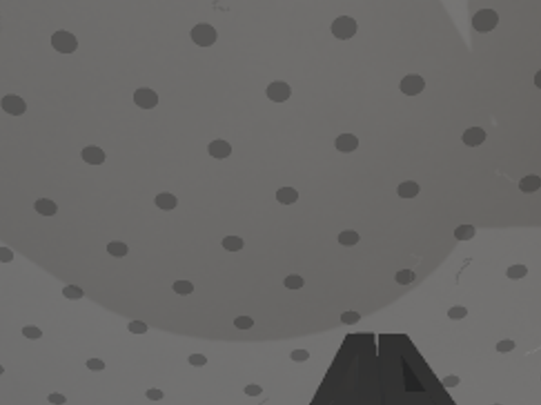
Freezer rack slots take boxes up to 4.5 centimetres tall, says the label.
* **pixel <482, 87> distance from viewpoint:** 9.7 centimetres
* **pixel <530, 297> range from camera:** 12.2 centimetres
